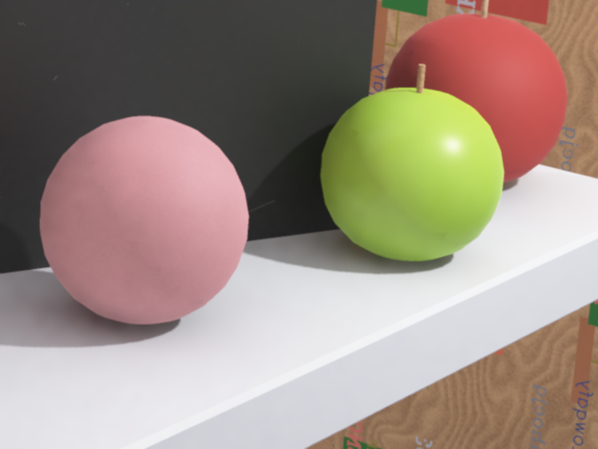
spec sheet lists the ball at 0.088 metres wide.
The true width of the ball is 0.088 metres.
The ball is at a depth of 0.978 metres.
